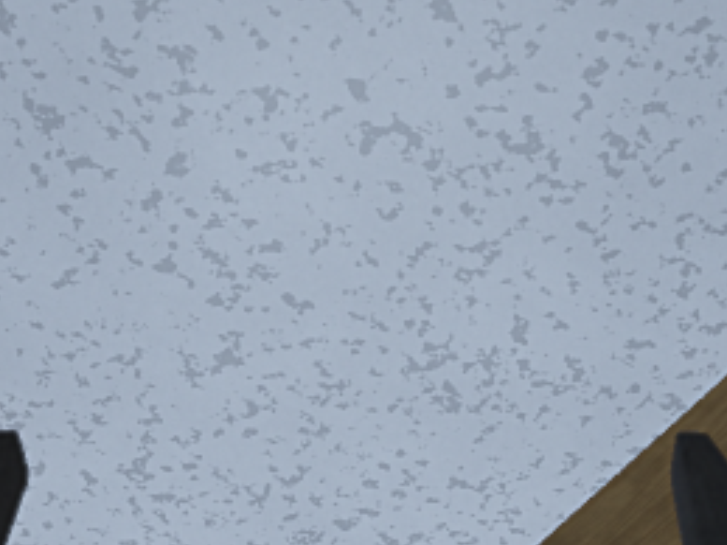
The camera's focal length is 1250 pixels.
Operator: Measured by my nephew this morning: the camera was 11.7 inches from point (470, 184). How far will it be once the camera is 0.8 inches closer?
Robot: 10.9 inches
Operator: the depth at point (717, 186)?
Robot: 11.6 inches
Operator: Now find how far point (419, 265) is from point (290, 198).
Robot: 1.5 inches
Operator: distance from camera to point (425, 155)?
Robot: 11.5 inches
